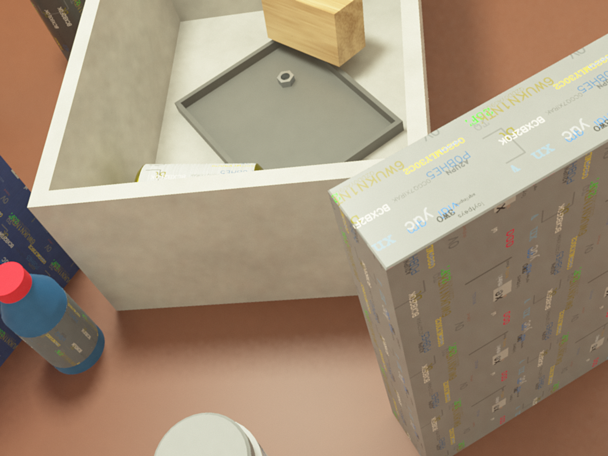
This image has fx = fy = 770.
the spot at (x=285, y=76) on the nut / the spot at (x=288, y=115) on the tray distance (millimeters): 54
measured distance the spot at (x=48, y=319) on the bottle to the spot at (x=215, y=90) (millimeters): 335
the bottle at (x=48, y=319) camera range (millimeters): 618
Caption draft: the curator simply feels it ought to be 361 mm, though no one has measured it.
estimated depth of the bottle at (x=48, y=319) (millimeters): 618
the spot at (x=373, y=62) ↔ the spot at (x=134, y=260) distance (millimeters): 350
